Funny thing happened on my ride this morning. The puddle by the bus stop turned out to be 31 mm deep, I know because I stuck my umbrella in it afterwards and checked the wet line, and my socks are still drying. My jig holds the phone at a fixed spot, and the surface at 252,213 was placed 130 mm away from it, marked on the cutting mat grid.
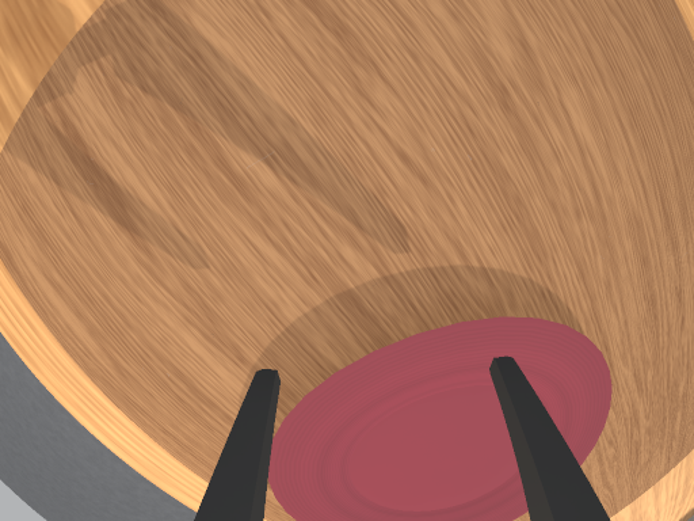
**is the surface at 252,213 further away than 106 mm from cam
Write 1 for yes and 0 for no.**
1

